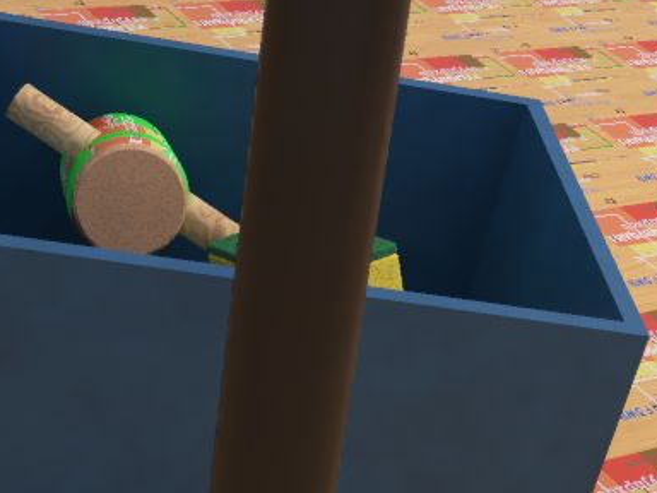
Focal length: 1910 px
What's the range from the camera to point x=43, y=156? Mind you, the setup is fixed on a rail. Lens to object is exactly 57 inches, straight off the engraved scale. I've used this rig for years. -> 57 inches.
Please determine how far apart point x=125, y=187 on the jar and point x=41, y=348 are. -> Around 7 inches.
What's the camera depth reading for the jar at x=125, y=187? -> Around 51 inches.
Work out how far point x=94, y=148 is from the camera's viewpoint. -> Around 52 inches.
